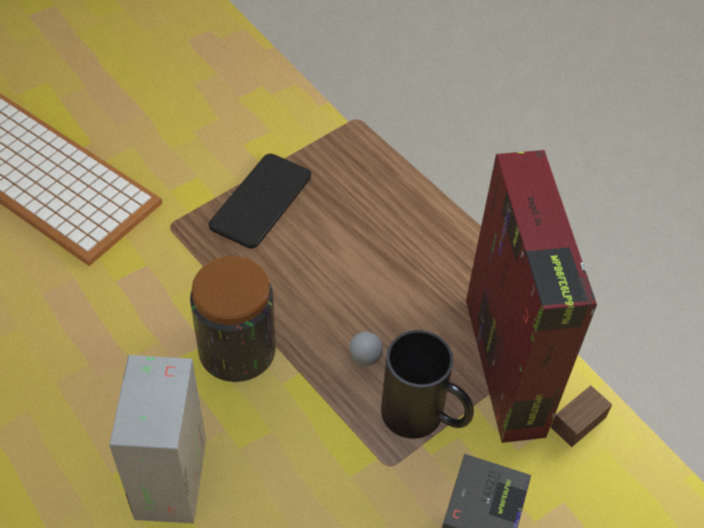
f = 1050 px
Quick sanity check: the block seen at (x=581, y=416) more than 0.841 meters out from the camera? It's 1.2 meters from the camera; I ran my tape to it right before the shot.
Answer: Yes.
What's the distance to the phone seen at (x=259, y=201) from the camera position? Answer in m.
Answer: It's 1.408 meters away.
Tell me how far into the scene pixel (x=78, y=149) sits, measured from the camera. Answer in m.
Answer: The depth is 1.448 meters.
